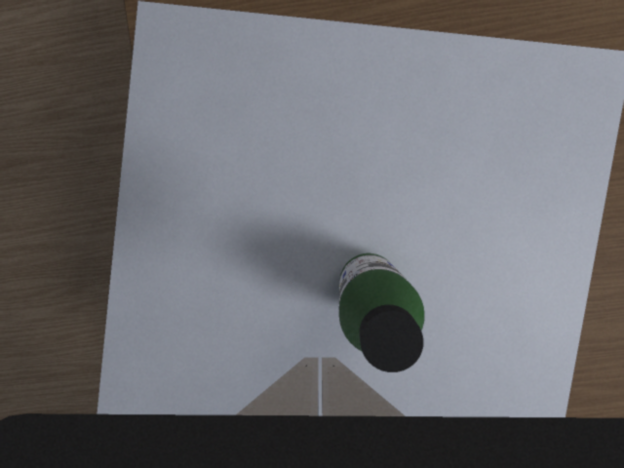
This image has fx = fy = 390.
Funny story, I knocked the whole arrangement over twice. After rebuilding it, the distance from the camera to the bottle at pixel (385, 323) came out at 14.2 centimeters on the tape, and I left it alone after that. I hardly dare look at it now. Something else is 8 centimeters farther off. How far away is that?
22.2 centimeters
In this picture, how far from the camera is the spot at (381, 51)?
25.3 centimeters
